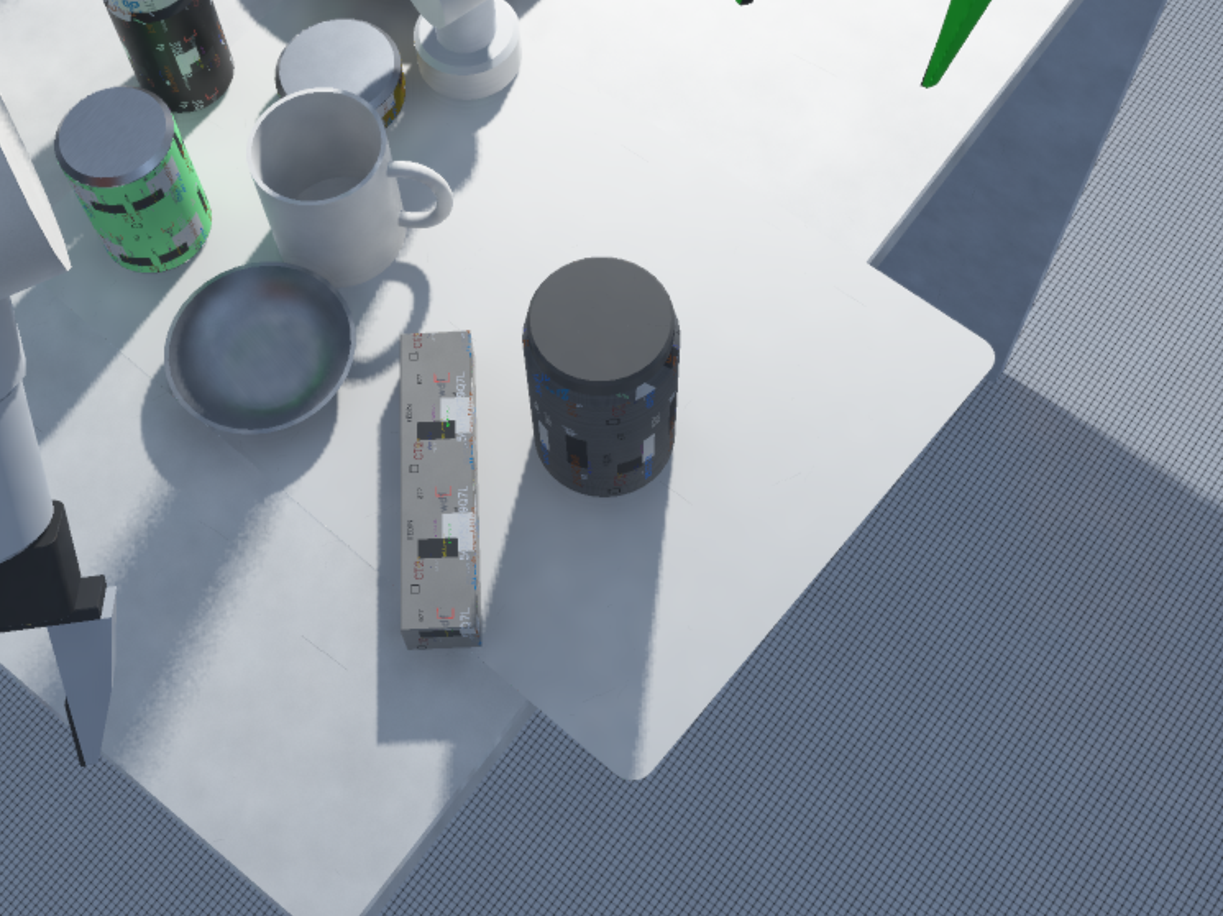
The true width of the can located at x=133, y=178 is 71 millimeters.
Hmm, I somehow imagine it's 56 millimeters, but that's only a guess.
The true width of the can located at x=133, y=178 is 71 millimeters.
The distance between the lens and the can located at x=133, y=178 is 977 millimeters.
